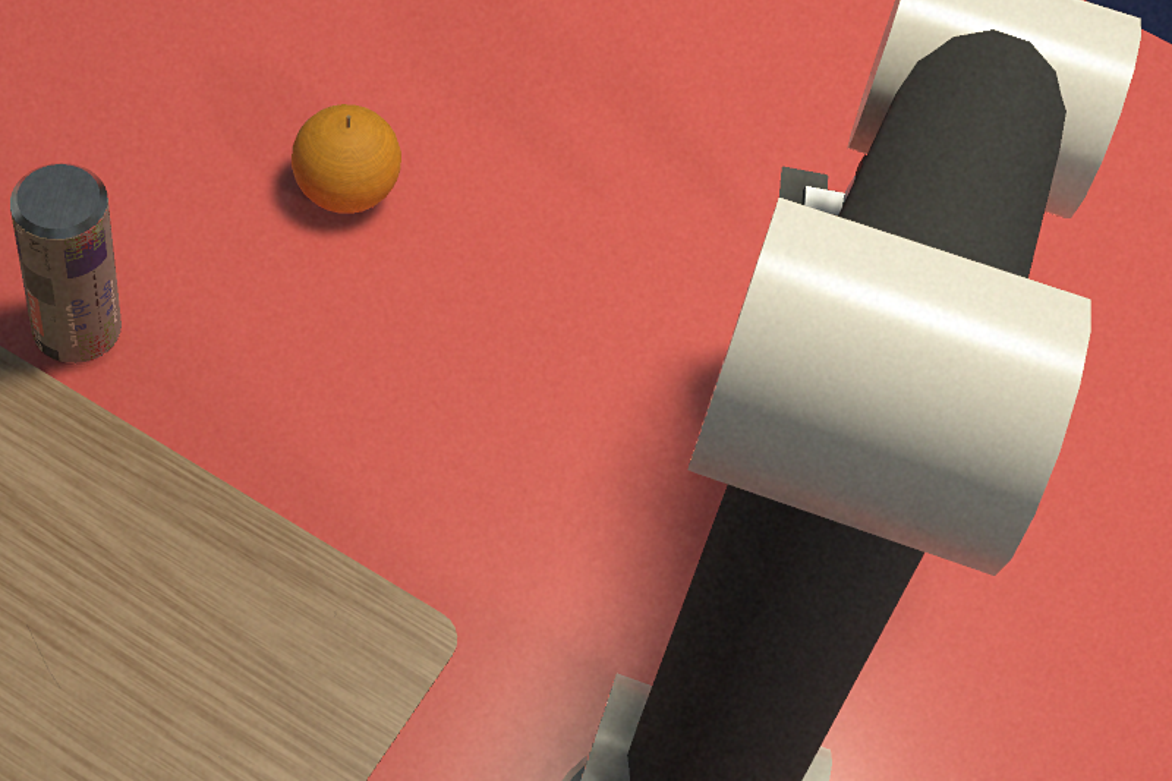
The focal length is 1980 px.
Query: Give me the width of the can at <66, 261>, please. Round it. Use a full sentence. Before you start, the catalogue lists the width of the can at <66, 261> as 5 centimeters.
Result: Width-wise, the can at <66, 261> comes in at 5 centimeters.
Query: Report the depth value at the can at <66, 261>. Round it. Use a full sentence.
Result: The can at <66, 261> sits 108 centimeters from the camera.
